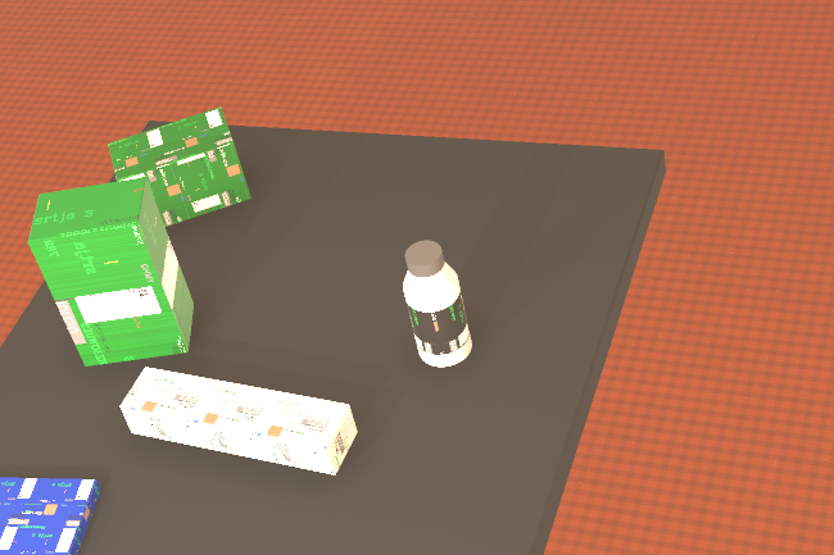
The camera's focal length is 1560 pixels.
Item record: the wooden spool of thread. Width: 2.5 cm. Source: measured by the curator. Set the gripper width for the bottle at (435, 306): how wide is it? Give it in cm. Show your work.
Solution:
Distance ≈ 127.1 cm
Edge pixels: (409, 309), (461, 297)
Span in the image = √((461 − 409)² + (309 − 297)²) = 53 px
Physical span = distance × span in the image / focal length = 127.1 × 53 / 1560 = 4.3 cm
